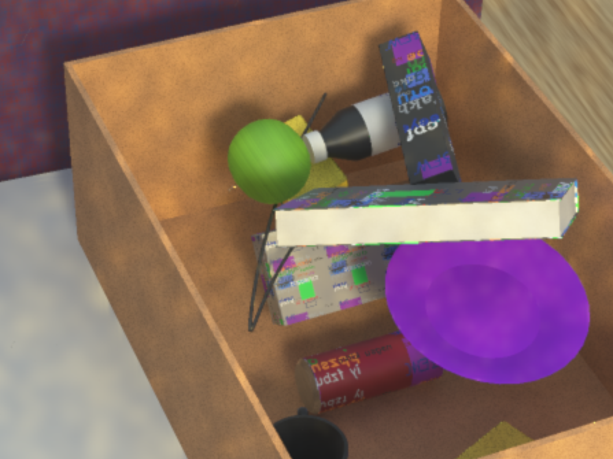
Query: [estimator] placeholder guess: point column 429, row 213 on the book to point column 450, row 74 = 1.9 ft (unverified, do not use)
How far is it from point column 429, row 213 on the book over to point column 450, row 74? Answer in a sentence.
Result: It's about 1.4 ft.
